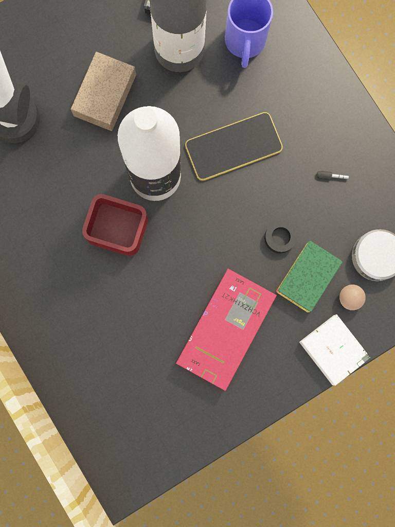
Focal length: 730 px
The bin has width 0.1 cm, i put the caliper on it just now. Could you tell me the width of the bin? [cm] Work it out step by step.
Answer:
0.1 cm can't be right, so I'll go by the picture.
Distance: about 120.7 cm
Endpoints: (87, 216), (143, 233)
Span in the image = sqrt((143 - 87)^2 + (233 - 216)^2) = 59 px
Physical span = distance * span in the image / focal length = 120.7 * 59 / 730 = 9.8 cm
